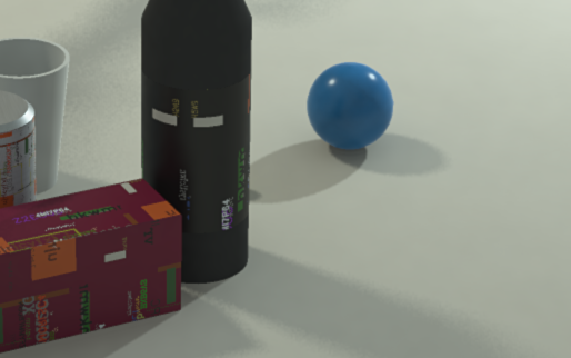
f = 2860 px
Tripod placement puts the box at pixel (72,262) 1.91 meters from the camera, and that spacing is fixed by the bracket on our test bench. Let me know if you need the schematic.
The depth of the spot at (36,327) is 1.92 meters.
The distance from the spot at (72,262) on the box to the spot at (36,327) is 0.05 meters.
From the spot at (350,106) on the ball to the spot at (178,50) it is 0.26 meters.
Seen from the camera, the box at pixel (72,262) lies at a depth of 1.91 meters.
